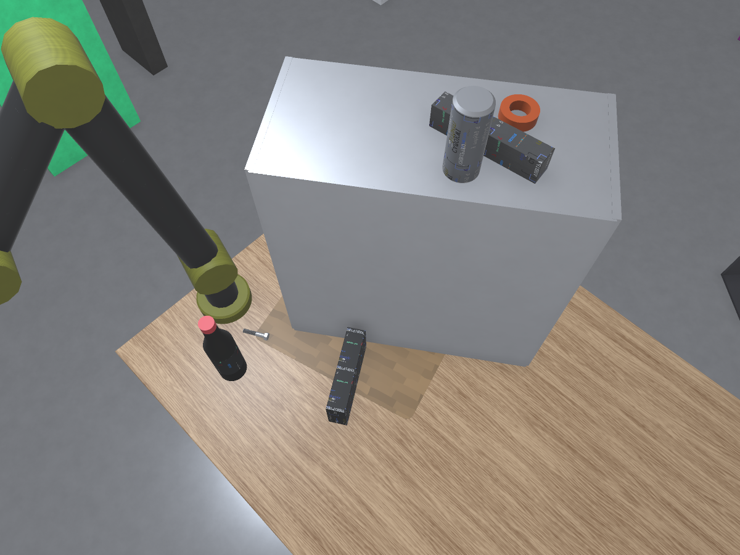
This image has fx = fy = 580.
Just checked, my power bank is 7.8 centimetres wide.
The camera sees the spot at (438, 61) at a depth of 299.6 centimetres.
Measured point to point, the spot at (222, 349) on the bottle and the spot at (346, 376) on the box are 24.9 centimetres apart.
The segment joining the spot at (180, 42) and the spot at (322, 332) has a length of 243.9 centimetres.
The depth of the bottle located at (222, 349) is 111.6 centimetres.
